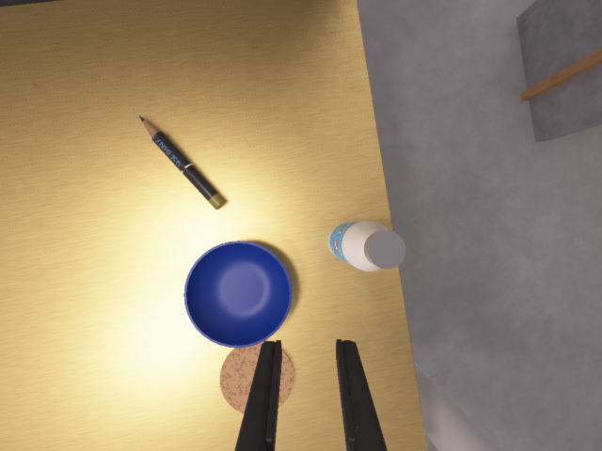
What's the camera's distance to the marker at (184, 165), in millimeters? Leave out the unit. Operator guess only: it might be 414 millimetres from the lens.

357

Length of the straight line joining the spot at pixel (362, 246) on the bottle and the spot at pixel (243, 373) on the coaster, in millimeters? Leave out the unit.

238

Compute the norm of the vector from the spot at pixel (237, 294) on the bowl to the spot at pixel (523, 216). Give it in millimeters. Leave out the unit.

1456

